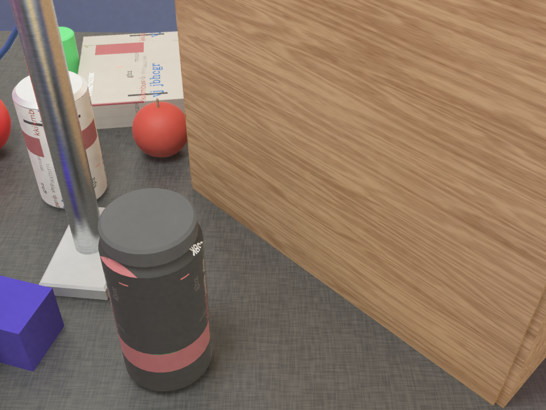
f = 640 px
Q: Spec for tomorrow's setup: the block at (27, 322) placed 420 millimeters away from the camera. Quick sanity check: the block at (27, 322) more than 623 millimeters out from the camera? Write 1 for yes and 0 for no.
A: 0
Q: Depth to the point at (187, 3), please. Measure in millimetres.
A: 518 millimeters.
